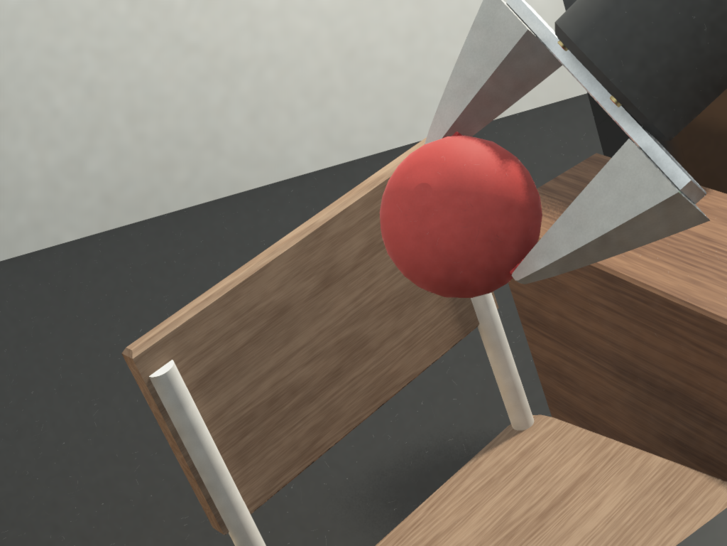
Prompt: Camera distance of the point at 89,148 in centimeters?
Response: Around 359cm.

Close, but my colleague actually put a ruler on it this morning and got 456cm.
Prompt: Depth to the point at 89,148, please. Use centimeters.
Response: 456cm.

